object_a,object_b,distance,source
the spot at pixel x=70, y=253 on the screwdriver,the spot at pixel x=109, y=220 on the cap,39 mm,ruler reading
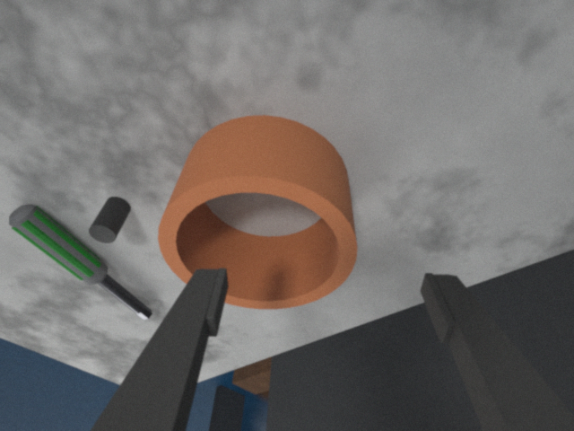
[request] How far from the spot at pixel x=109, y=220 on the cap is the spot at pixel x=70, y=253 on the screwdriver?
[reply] 39 mm
